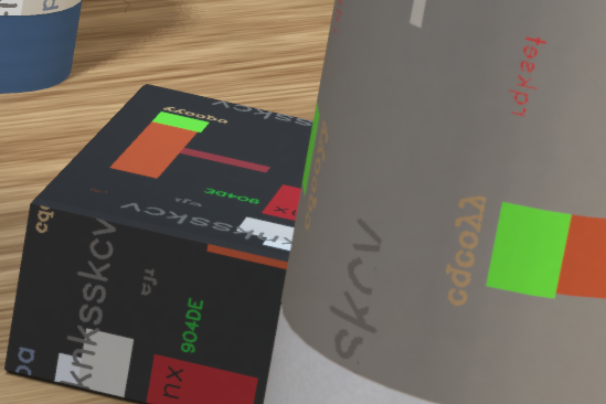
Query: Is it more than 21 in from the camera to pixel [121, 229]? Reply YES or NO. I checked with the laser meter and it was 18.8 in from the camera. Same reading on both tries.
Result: NO
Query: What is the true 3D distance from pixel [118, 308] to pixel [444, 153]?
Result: 3.4 in
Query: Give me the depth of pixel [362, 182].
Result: 16.2 in
